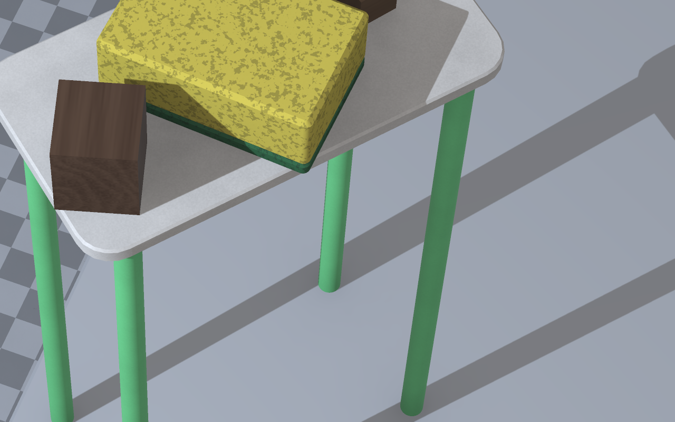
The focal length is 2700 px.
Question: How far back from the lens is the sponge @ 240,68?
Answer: It's 39.2in away.

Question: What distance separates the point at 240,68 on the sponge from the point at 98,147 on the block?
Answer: Looks like 2.5in.

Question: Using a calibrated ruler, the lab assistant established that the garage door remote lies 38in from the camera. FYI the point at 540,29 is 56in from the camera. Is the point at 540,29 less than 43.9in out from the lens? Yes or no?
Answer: no

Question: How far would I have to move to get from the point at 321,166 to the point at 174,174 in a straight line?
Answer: It comes to 14.3in.

